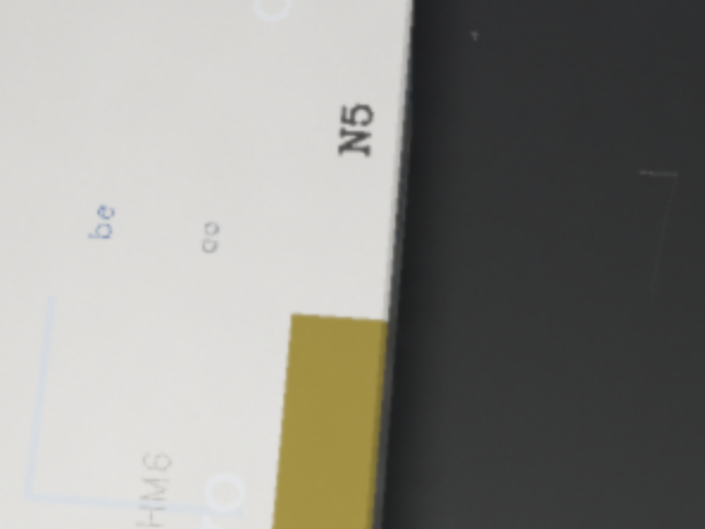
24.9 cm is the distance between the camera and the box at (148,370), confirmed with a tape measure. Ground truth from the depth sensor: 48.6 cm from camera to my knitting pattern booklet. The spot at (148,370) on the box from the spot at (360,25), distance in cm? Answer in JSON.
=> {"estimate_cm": 5.5}
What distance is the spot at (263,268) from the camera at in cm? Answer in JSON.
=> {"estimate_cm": 25.2}
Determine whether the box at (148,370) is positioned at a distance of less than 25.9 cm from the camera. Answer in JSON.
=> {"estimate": true}
